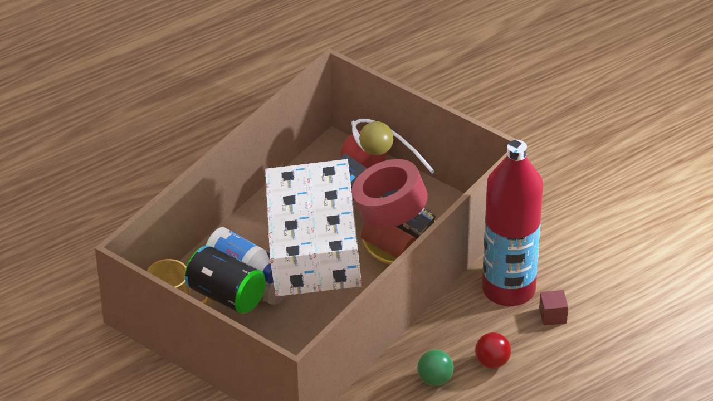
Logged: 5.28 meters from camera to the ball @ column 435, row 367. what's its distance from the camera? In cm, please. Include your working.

Depth = 528.0 cm (from the question)
Answer: 528.0 cm
